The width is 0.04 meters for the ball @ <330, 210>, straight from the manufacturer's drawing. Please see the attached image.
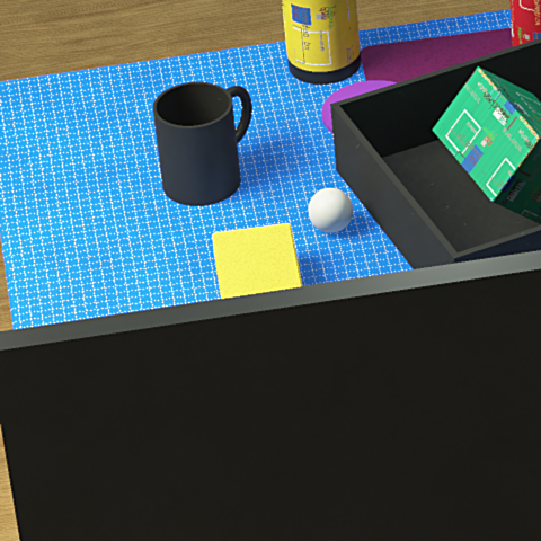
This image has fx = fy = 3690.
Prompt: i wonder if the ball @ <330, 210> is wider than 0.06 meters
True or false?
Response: False

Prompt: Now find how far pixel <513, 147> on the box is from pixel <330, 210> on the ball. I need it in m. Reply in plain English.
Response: I get 0.18 meters.

